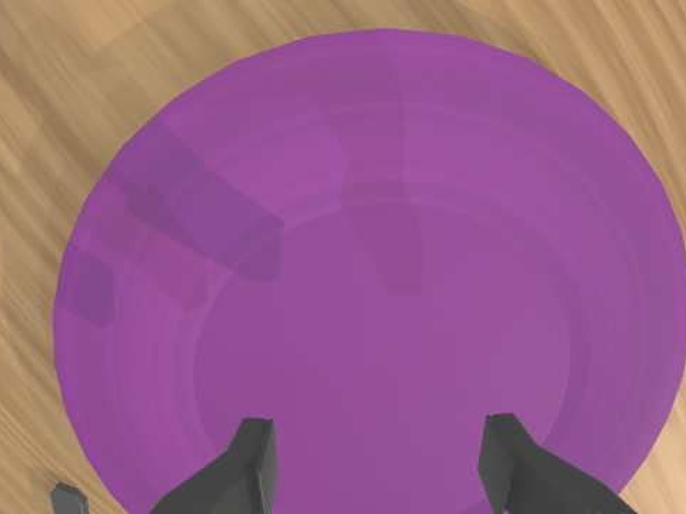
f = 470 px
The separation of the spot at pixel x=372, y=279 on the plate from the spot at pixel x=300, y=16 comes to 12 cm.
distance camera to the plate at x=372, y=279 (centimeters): 20.9
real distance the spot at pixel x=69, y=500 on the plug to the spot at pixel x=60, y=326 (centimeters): 13.9
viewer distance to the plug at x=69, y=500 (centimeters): 24.2
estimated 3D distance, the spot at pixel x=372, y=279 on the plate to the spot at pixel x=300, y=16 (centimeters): 12
